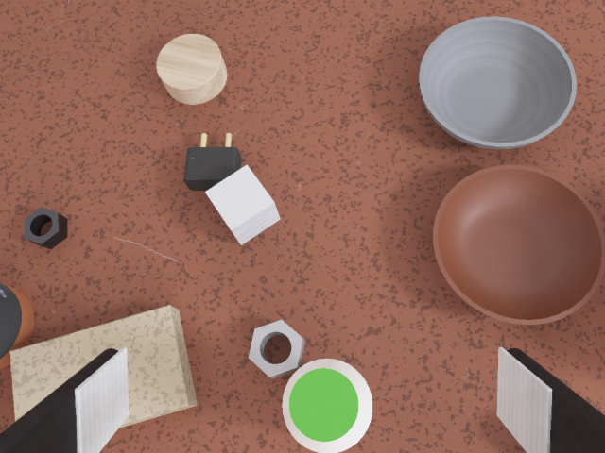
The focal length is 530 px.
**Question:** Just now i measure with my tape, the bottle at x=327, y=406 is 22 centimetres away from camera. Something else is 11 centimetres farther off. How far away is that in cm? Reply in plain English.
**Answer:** It works out to 33 centimetres.

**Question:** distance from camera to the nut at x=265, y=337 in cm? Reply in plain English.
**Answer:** That's 33.5 centimetres.

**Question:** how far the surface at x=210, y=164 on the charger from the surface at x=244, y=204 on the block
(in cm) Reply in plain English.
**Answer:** Straight line: 4.8 centimetres.

